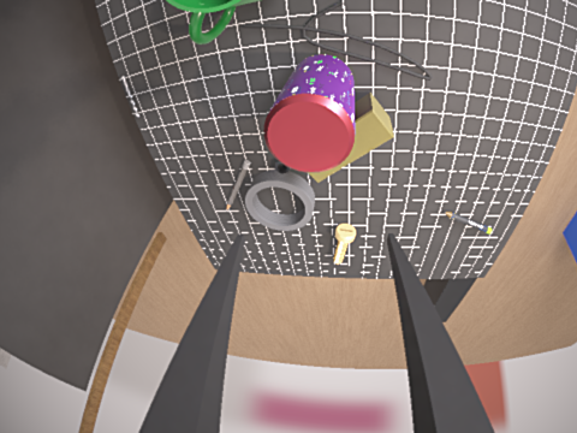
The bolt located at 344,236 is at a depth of 40.5 cm.
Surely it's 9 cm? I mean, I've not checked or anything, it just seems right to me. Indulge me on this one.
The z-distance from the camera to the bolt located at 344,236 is 40.5 cm.
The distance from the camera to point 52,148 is 39.9 cm.
